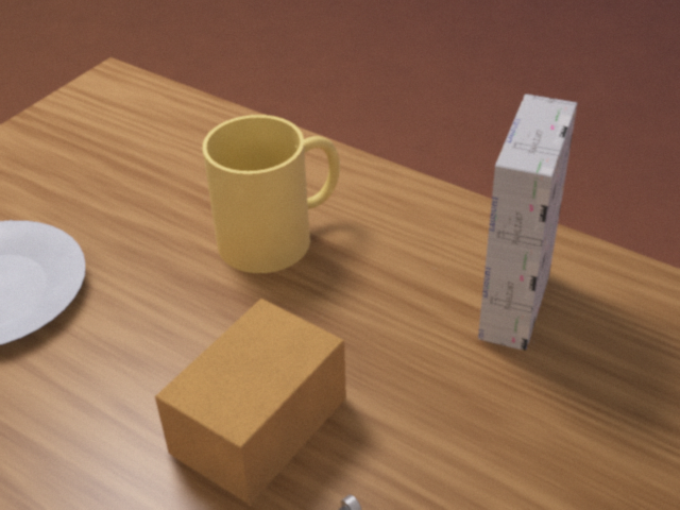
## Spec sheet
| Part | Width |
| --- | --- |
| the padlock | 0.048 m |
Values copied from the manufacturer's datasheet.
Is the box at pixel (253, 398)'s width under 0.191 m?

yes

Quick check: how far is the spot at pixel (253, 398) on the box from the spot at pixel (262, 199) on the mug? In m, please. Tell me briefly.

Just about 0.194 m.

